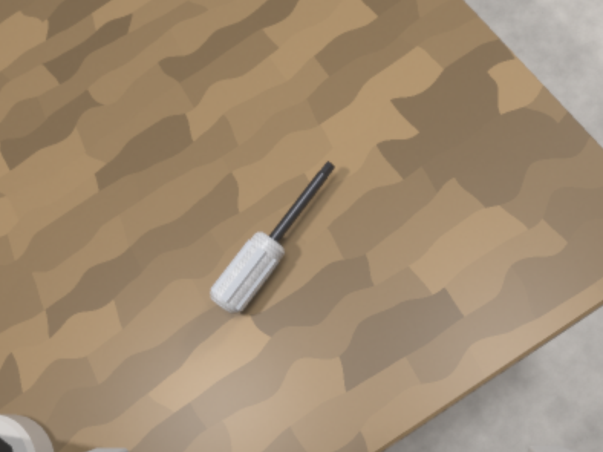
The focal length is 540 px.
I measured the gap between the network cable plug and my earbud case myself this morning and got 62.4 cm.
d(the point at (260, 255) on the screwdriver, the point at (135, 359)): 12.5 cm
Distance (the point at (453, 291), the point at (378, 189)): 9.4 cm
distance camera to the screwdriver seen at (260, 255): 37.1 cm
